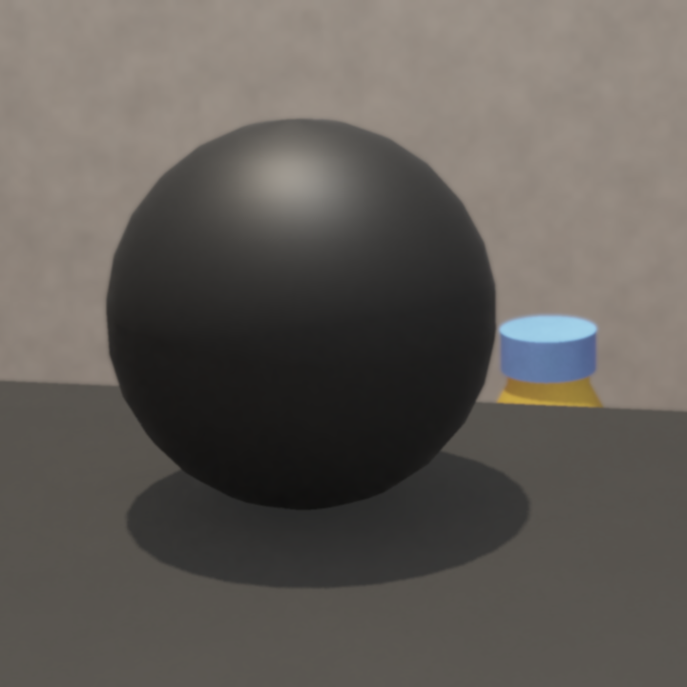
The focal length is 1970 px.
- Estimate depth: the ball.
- ~30.5 cm.
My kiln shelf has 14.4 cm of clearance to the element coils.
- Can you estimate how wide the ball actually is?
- ~6.4 cm.
